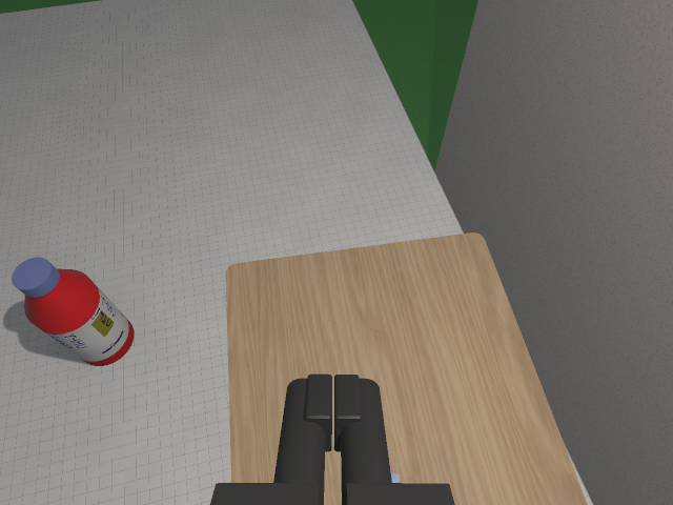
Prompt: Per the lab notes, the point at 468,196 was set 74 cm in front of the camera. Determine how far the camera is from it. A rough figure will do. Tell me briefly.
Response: From what you told me, 74 cm.

